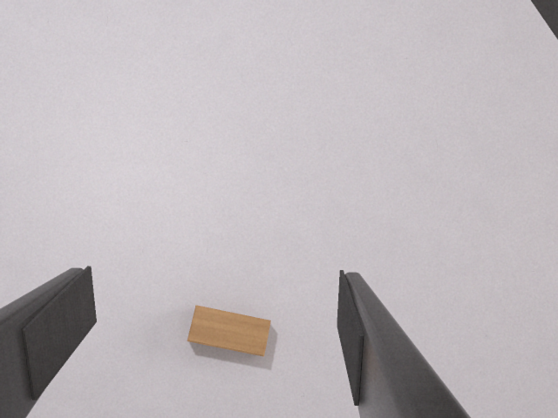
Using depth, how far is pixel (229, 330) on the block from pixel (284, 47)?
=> Straight line: 29.9cm.
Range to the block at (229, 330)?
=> The block at (229, 330) sits about 38.3cm away.
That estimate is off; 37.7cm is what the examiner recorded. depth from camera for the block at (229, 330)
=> It's 37.7cm.
